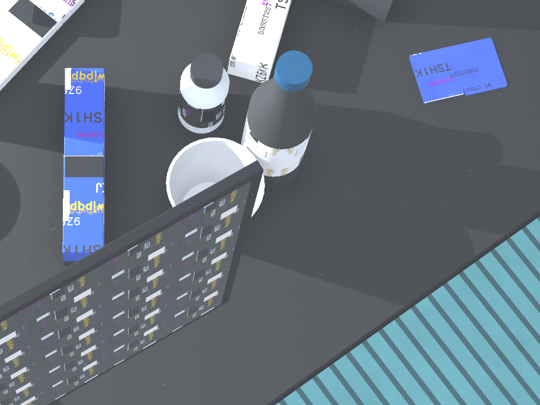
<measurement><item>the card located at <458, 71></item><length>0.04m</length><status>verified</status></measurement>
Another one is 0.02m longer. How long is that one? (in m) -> 0.06m.
